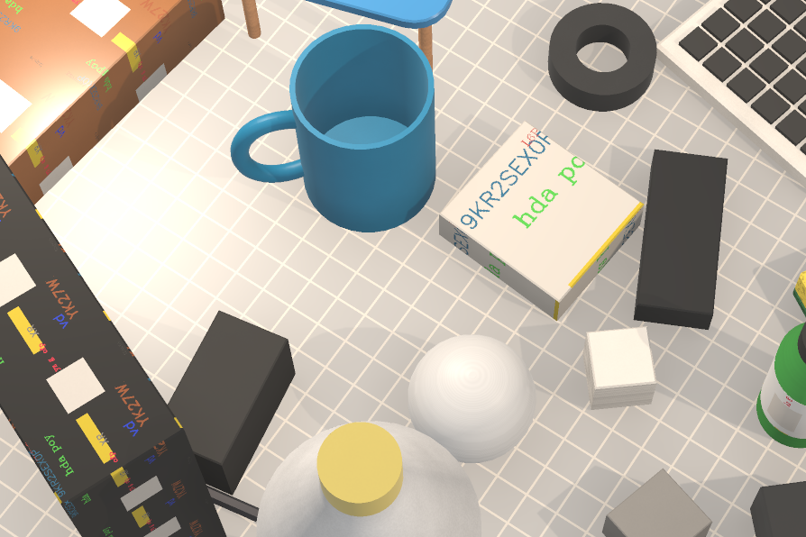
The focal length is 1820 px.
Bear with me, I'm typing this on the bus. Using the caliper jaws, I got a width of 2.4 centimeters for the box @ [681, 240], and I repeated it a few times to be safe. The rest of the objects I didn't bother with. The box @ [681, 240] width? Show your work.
Real size ≈ 2.4 cm (given)
So the width is 2.4 cm.
